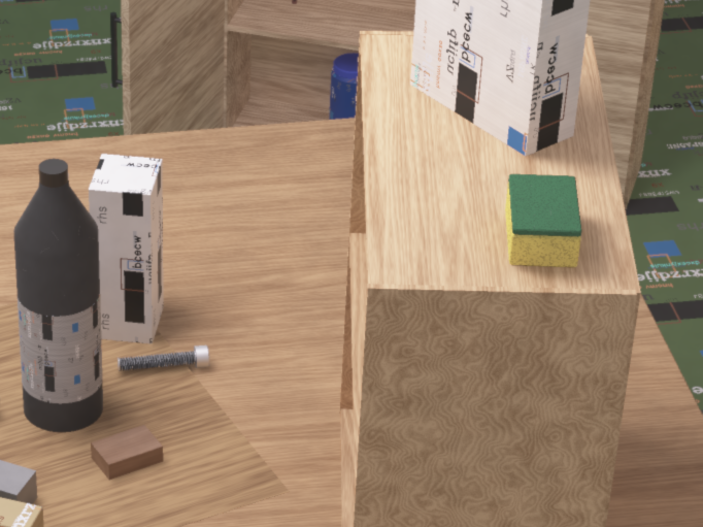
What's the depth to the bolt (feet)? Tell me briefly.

Around 8.4 feet.

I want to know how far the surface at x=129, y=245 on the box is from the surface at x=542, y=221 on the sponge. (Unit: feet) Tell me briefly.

It comes to 2.4 feet.

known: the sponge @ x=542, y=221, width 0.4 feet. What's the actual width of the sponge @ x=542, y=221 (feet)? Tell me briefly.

0.4 feet, going by the figure you gave.

